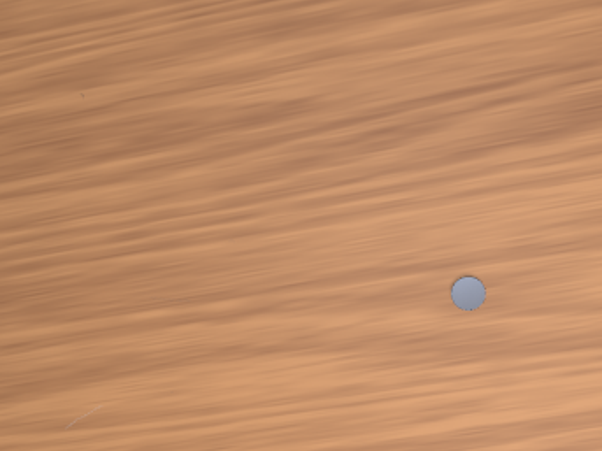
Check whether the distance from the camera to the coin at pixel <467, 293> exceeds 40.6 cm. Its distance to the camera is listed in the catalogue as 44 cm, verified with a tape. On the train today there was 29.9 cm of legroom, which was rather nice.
Yep
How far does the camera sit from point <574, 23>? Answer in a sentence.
Along the camera's viewing axis, point <574, 23> is 41 cm out.
